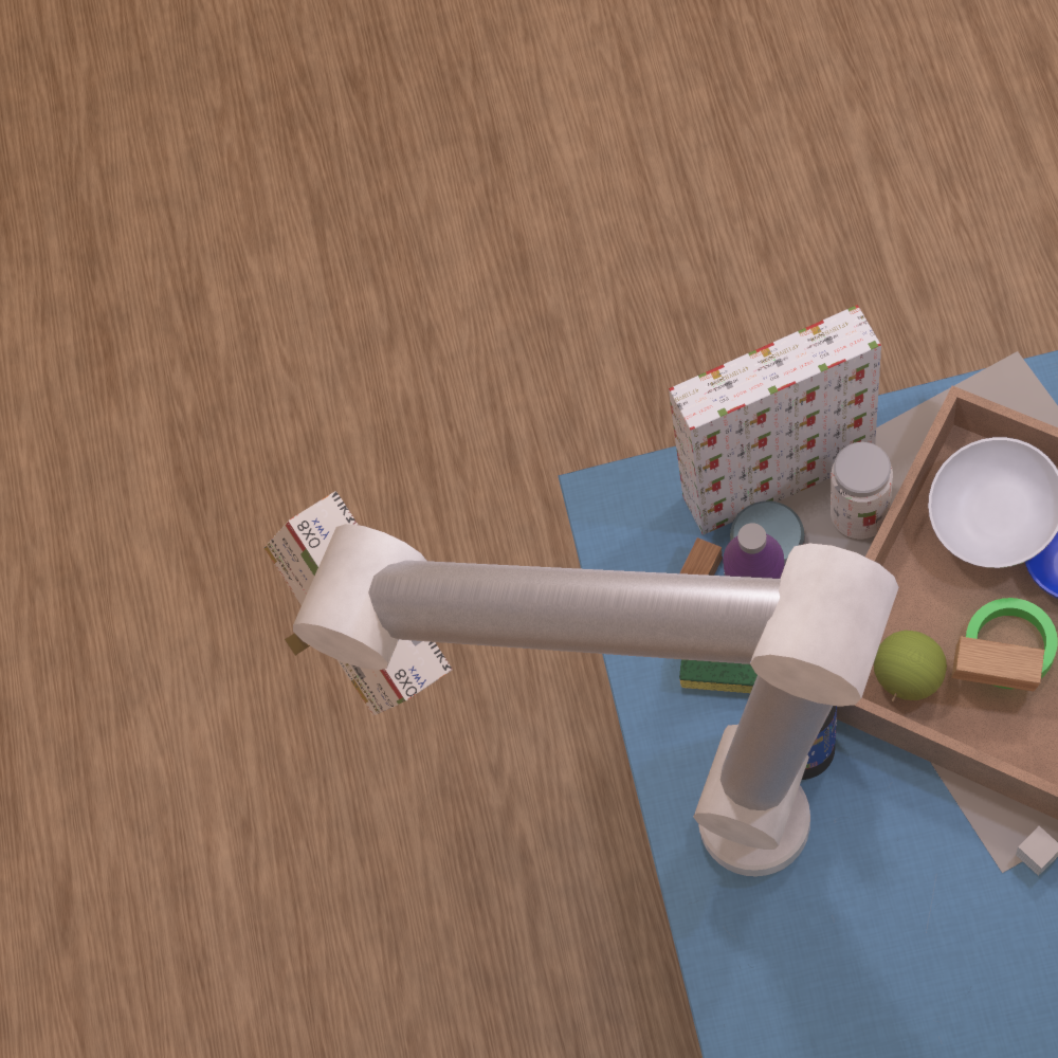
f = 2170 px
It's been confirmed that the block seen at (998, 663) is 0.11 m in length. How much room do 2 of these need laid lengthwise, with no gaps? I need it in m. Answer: 0.22 m
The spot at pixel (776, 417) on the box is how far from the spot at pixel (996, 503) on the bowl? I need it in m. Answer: 0.36 m
